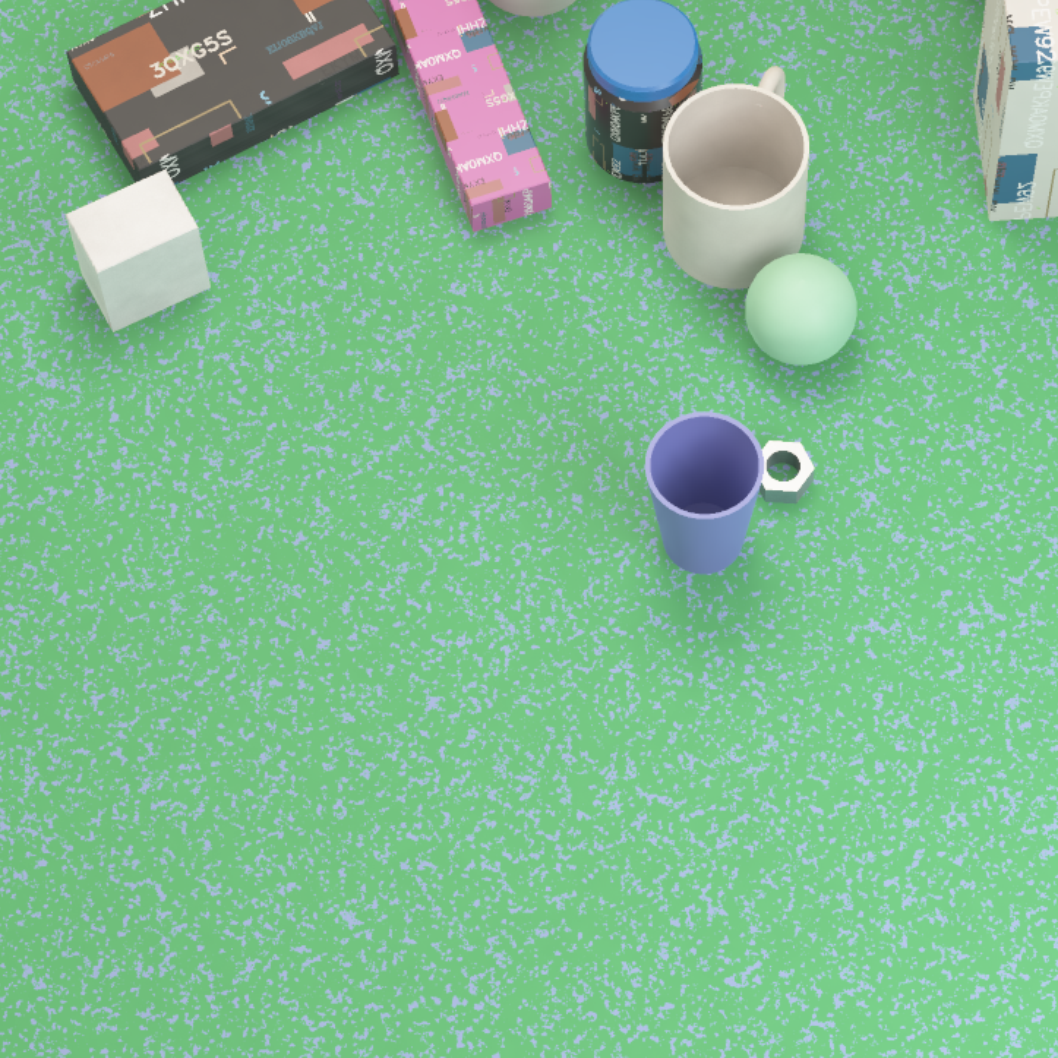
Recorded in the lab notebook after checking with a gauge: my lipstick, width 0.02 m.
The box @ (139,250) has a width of 0.08 m.
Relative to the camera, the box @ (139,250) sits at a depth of 2.32 m.
